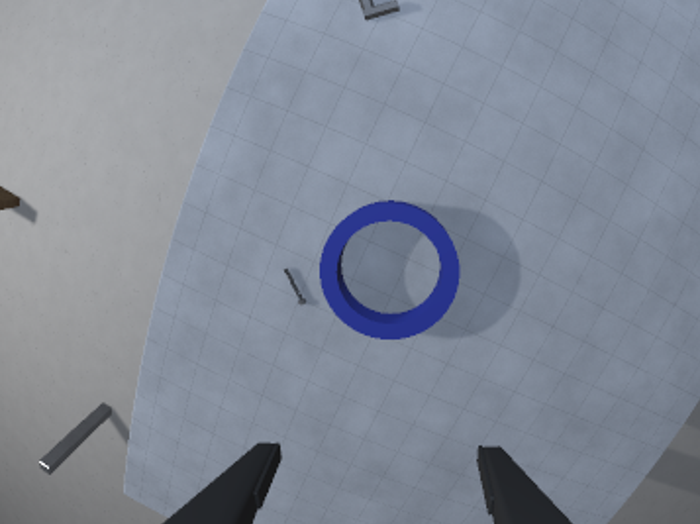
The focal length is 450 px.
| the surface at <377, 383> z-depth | 36.9 centimeters |
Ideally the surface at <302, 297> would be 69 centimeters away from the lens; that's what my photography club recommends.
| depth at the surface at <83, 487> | 165.9 centimeters |
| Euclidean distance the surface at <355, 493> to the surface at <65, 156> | 148.2 centimeters |
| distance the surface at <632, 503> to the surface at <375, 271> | 172.6 centimeters |
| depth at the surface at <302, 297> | 36.1 centimeters |
